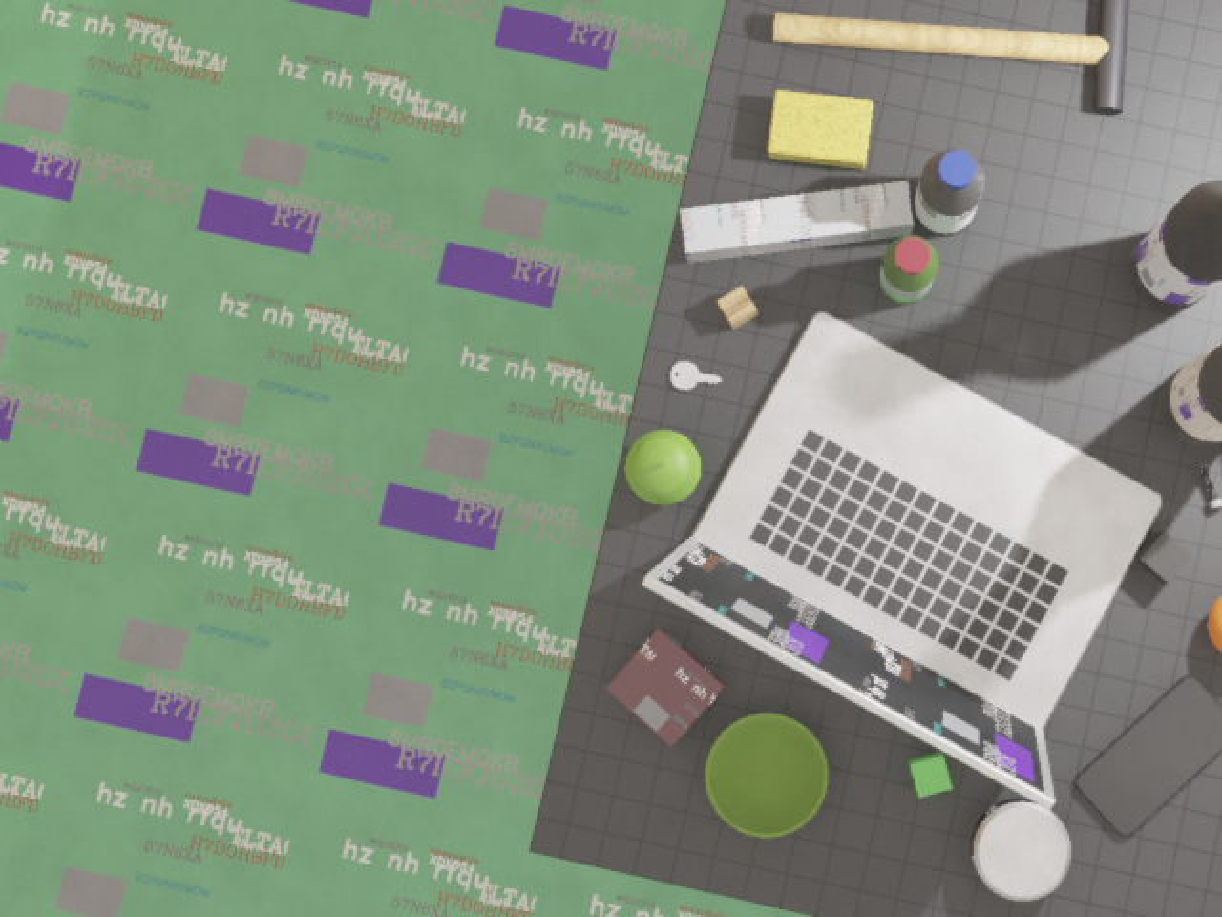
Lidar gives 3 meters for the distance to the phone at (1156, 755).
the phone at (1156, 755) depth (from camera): 3 meters
